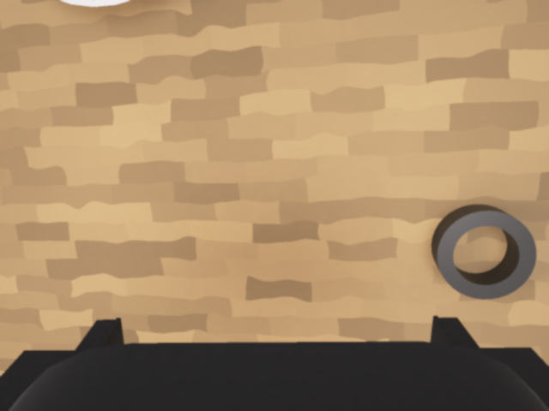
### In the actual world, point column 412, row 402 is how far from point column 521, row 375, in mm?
54

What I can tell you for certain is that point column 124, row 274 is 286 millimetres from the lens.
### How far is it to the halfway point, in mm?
143

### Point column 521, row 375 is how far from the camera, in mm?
100

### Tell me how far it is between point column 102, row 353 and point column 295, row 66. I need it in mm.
200

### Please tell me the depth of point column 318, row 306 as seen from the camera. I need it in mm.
265

